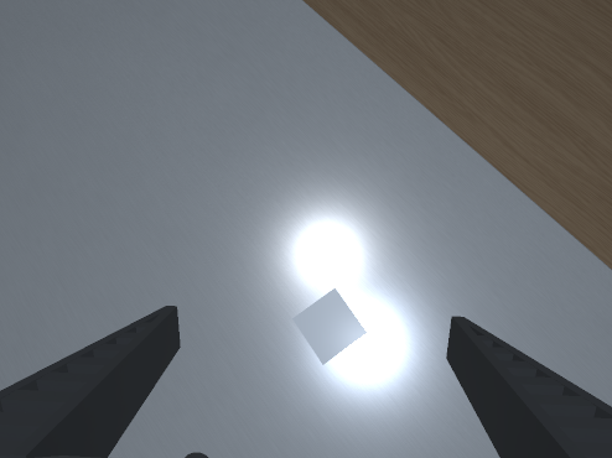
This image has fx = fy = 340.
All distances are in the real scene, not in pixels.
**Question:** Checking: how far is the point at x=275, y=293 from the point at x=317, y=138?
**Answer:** 0.152 m.

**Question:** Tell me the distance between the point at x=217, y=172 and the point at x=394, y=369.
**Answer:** 0.235 m.

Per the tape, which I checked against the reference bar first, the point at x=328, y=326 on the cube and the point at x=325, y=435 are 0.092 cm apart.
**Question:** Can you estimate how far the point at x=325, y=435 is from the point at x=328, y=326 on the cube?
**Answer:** I think there's been a mix-up: it looks like 0.092 m, not 0.092 cm.

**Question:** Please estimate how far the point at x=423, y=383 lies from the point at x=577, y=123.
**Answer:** 1.438 m.

